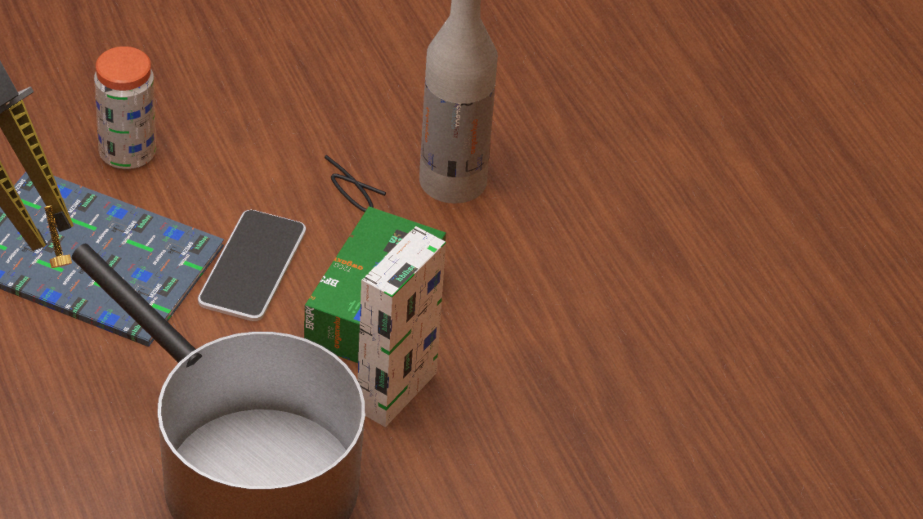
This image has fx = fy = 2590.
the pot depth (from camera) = 263 centimetres
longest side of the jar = 14 centimetres
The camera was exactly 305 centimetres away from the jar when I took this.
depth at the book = 303 centimetres
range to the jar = 305 centimetres
